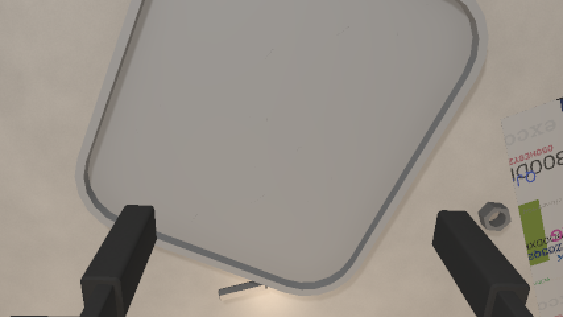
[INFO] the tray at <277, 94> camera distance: 26.3 cm
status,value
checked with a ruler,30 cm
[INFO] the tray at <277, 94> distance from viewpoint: 30 cm
